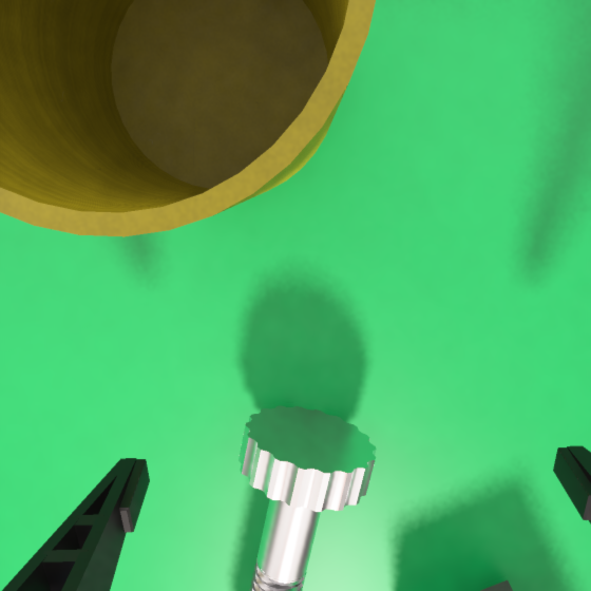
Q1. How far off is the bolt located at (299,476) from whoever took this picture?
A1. around 14.2 cm

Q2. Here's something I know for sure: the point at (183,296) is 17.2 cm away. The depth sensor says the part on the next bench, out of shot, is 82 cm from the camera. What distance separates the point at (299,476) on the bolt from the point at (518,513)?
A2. around 8.9 cm

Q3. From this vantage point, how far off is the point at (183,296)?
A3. 17.2 cm

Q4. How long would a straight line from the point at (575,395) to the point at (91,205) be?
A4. around 15.9 cm

